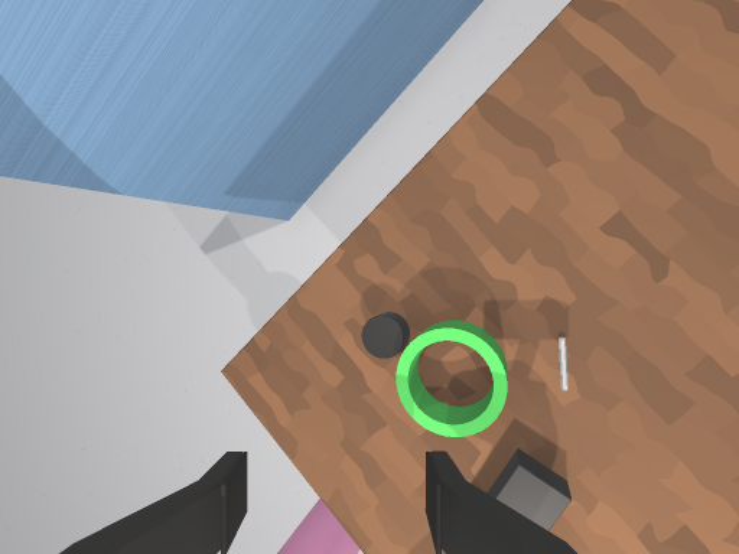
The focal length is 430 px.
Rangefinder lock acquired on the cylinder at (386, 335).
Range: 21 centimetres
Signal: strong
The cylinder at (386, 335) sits 21 centimetres from the camera.
